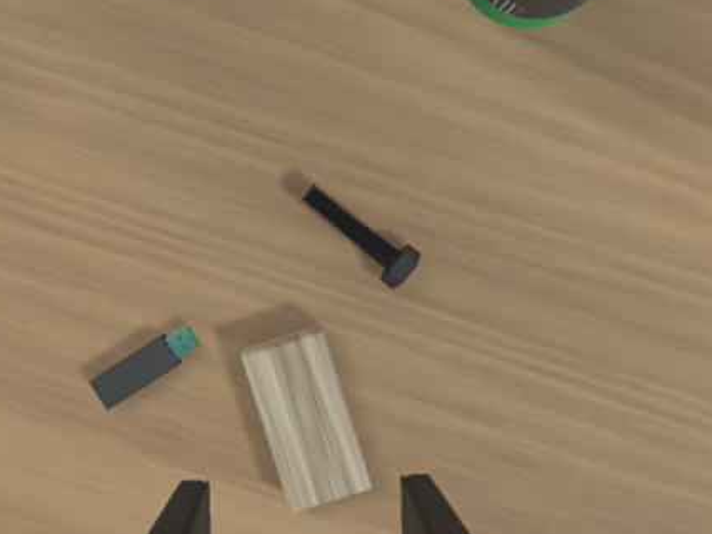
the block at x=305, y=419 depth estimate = 31.5 centimeters
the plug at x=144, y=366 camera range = 31.8 centimeters
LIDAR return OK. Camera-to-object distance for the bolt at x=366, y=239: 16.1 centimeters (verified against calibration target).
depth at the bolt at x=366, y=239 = 16.1 centimeters
